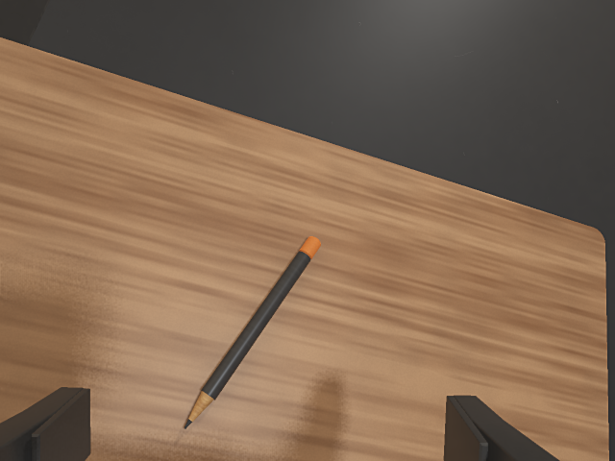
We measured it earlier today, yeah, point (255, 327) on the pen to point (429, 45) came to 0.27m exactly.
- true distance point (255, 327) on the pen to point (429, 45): 0.27m
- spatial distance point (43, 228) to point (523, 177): 0.34m
